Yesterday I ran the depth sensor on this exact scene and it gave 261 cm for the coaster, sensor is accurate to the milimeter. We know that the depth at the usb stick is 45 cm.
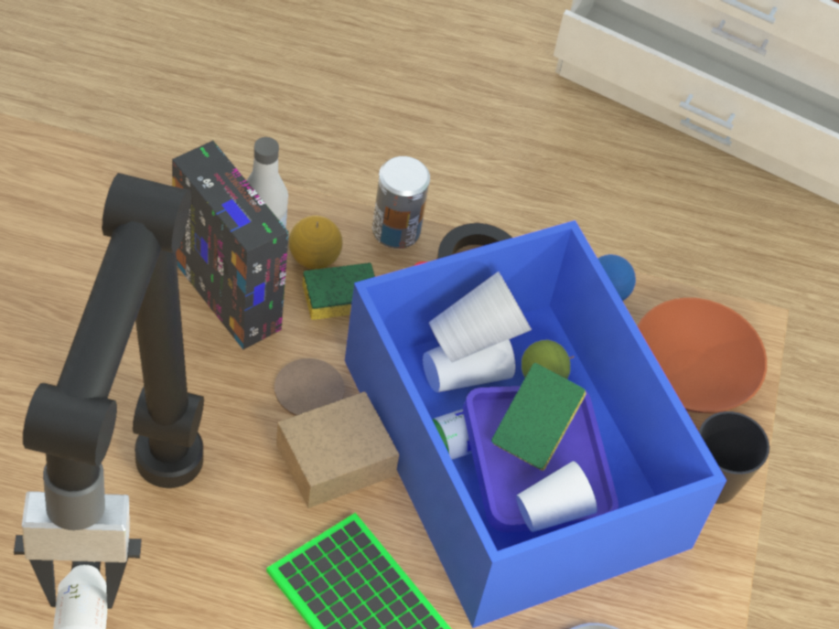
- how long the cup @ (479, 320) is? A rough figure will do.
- roughly 12 cm
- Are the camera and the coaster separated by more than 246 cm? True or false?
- true
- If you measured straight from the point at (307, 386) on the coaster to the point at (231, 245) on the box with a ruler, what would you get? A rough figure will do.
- roughly 26 cm
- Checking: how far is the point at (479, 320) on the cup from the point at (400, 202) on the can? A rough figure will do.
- roughly 27 cm
